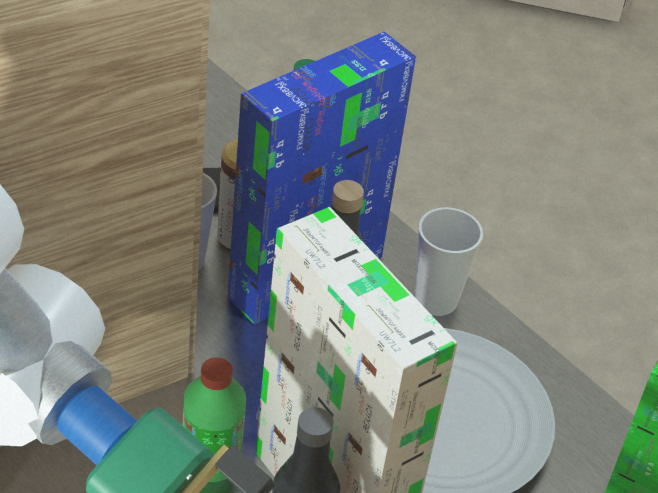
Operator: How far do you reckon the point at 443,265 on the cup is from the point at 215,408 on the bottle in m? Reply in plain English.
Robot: About 0.33 m, straight-line.
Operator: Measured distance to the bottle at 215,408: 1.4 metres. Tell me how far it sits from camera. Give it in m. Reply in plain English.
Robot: That's given as 1.4 m.
